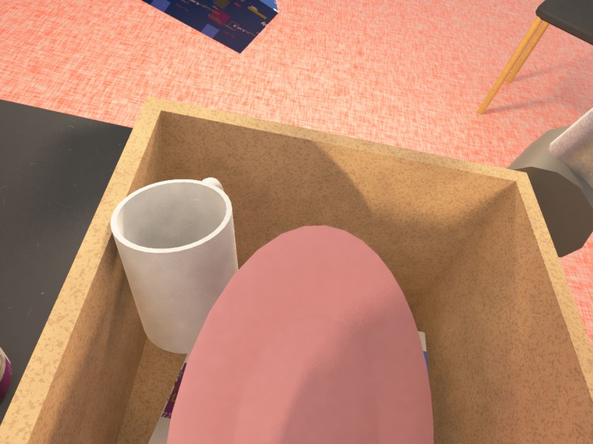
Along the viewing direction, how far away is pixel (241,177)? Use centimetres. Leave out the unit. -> 37.4
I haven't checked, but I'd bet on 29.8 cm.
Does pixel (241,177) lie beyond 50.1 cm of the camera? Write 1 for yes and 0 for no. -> 0
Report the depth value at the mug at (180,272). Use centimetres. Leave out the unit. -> 24.7
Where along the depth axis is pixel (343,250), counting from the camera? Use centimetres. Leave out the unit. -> 28.3
